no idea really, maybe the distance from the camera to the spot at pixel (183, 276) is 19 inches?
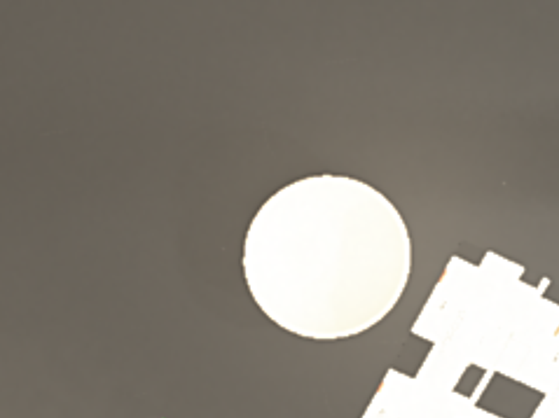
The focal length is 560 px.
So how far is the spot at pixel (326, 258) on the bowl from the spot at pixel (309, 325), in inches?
My estimate is 2.3 inches.
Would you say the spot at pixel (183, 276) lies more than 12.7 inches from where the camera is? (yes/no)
Yes.
